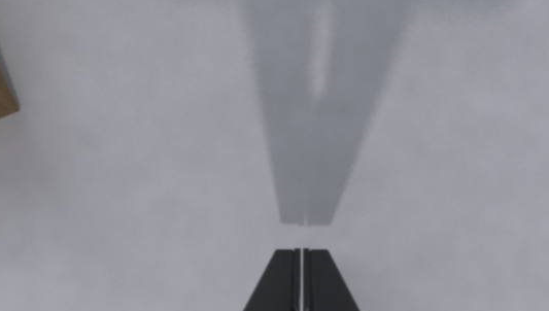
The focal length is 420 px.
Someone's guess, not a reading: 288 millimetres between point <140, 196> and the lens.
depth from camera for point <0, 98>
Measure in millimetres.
about 127 millimetres

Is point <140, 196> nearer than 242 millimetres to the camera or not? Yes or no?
yes

